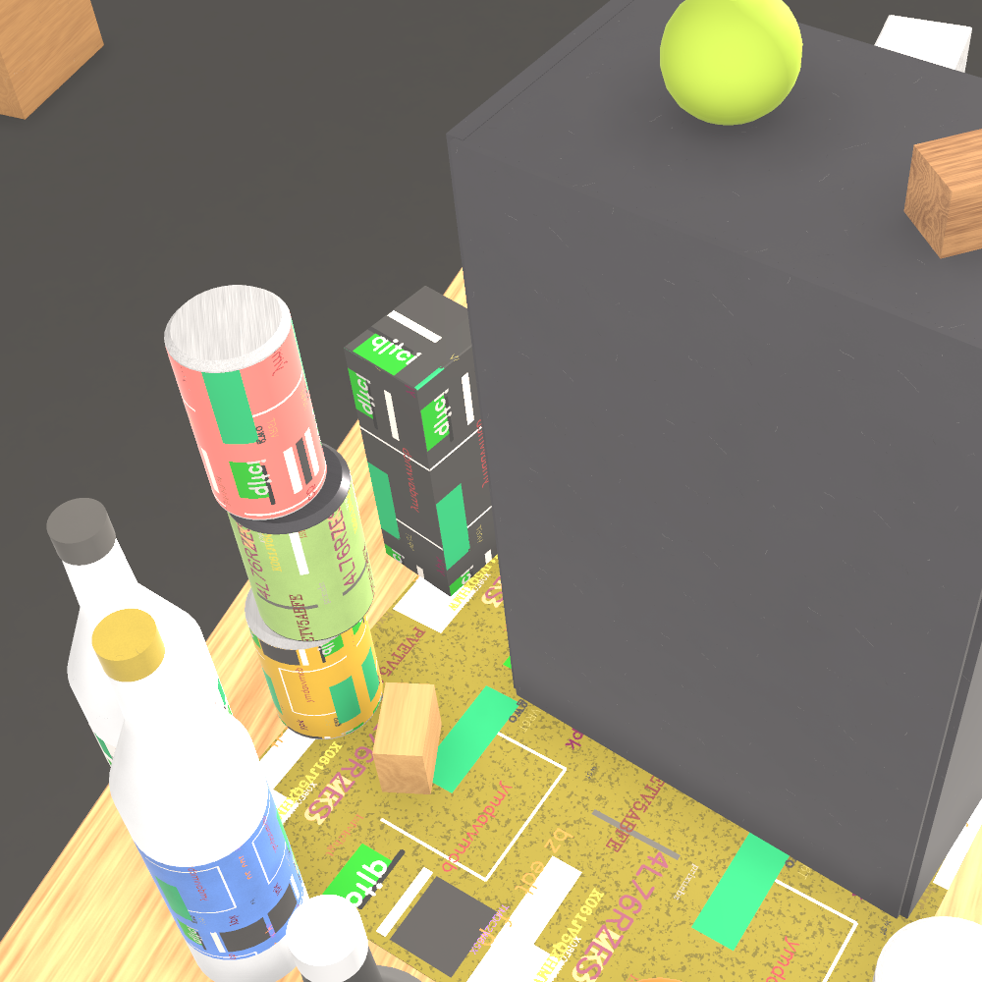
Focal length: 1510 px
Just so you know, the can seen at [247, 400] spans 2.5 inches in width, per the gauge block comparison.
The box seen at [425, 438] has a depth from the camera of 37.6 inches.
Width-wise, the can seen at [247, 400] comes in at 2.5 inches.
